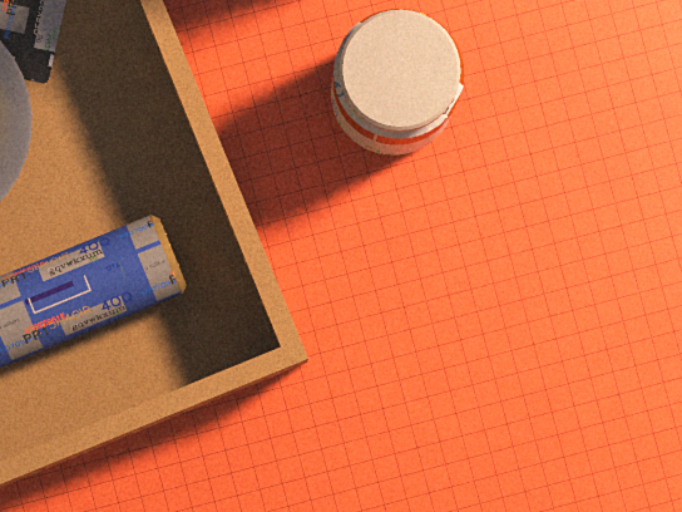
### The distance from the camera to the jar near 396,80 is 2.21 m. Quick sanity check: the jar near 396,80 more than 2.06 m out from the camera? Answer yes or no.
yes

